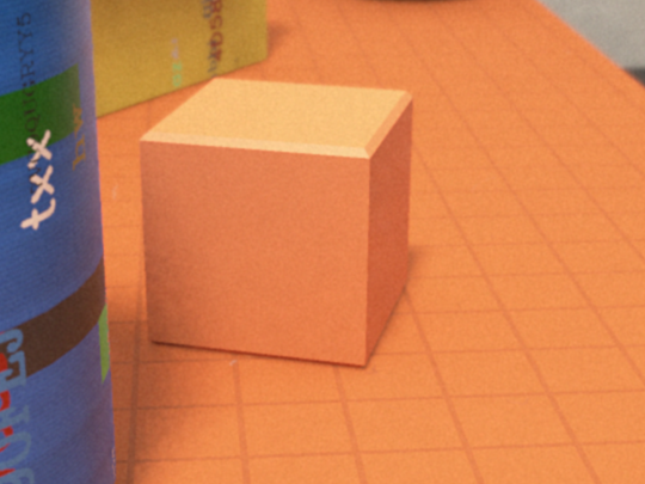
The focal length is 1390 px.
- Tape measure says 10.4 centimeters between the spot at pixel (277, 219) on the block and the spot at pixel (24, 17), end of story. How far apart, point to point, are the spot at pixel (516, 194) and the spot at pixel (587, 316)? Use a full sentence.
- A straight line from the spot at pixel (516, 194) to the spot at pixel (587, 316) would be 8.2 centimeters long.
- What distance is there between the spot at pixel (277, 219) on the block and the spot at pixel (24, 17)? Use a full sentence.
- Measured in 3D, the distance from the spot at pixel (277, 219) on the block to the spot at pixel (24, 17) is 10.4 centimeters.
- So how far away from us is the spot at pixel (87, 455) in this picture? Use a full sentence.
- The spot at pixel (87, 455) has a depth from the camera of 20.9 centimeters.
